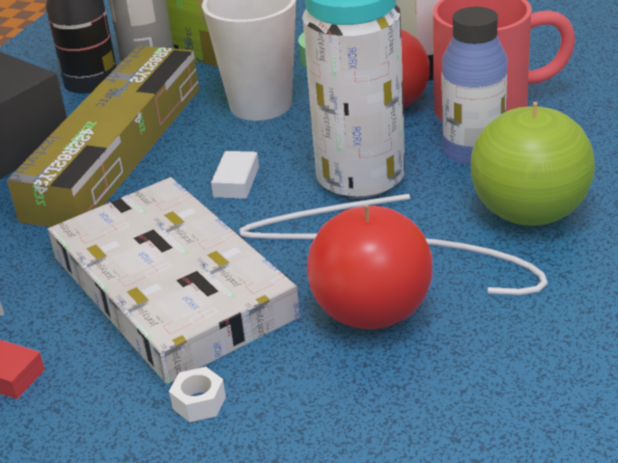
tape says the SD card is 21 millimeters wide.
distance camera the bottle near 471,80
Relative to the camera, the bottle near 471,80 sits at a depth of 749 millimeters.
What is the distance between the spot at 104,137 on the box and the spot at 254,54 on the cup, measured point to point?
The 3D distance between the spot at 104,137 on the box and the spot at 254,54 on the cup comes to 126 millimeters.
